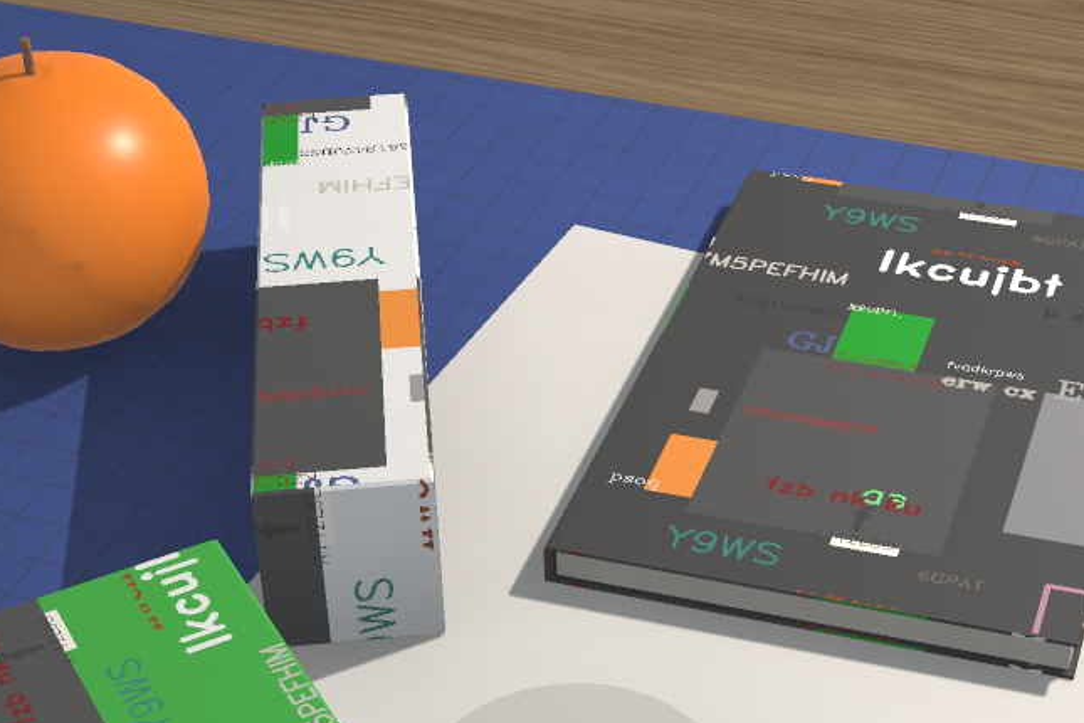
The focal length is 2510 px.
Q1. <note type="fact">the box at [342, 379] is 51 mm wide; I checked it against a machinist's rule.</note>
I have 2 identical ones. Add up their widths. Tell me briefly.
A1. That would be 102 mm.

